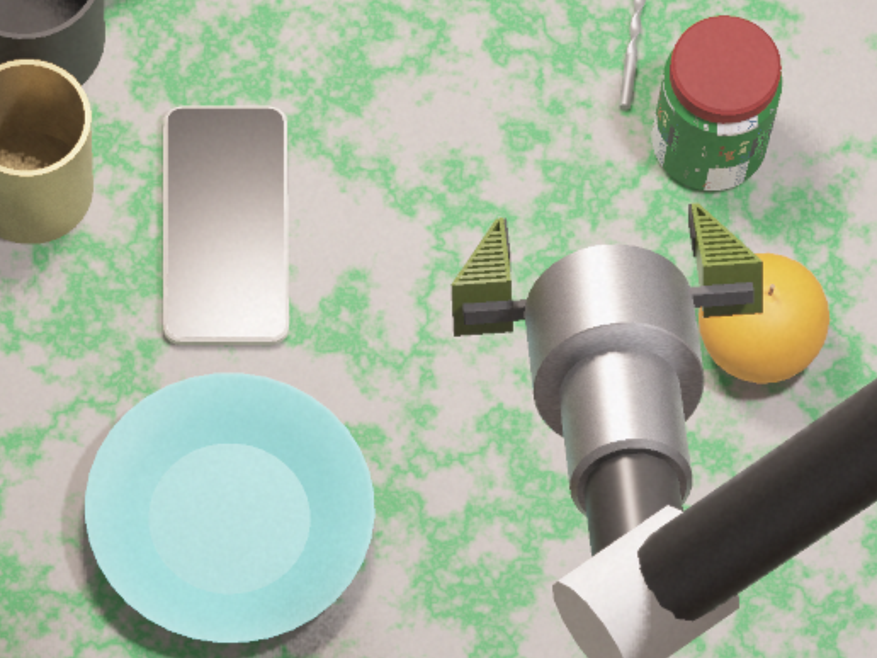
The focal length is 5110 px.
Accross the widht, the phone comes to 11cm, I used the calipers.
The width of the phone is 11cm.
